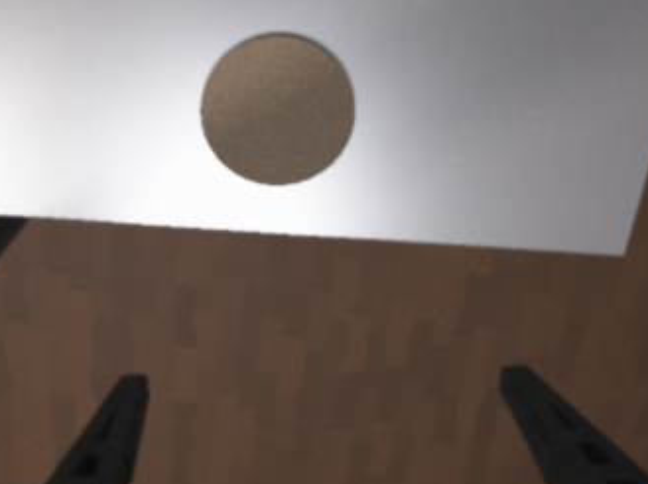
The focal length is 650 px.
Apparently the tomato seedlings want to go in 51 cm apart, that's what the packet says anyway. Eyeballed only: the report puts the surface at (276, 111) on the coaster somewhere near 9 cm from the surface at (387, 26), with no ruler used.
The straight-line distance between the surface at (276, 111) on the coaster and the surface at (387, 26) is 8 cm.
